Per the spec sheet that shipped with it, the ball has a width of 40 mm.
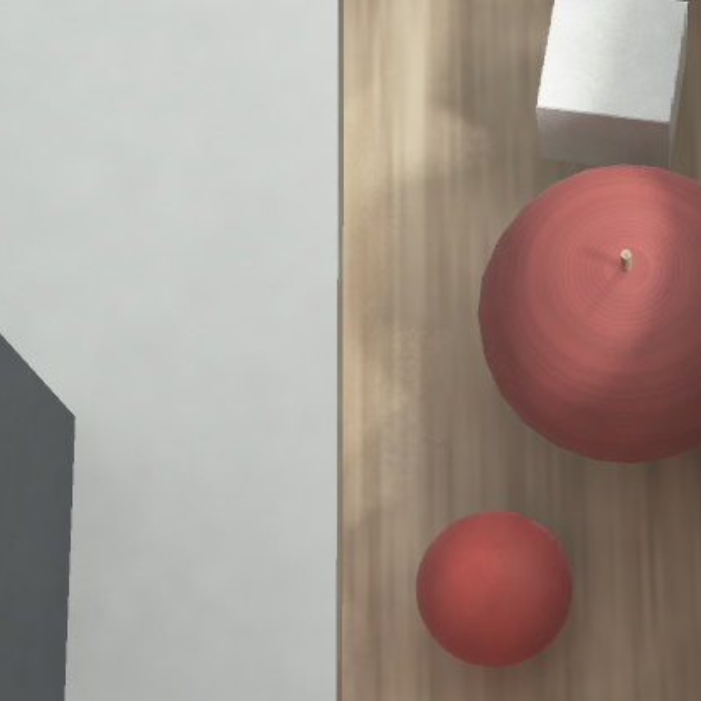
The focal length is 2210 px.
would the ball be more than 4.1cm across no
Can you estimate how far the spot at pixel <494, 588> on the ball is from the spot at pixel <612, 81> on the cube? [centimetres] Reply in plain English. It comes to 14.5cm.
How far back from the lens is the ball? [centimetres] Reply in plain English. Depth: 56cm.
